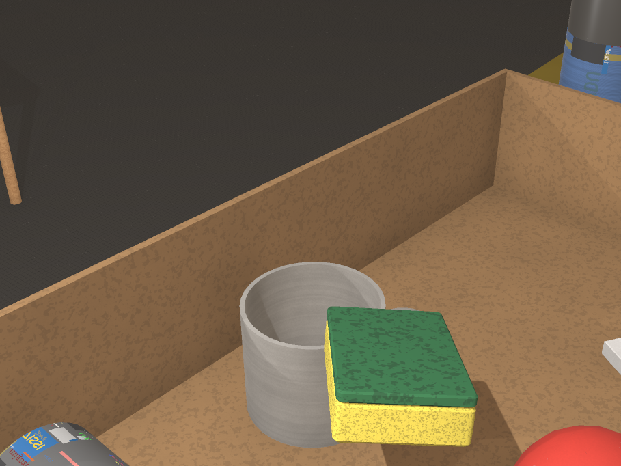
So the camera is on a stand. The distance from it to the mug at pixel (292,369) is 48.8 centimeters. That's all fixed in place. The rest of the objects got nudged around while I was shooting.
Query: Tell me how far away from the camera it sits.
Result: 48.8 centimeters
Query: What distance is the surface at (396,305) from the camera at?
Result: 64.3 centimeters
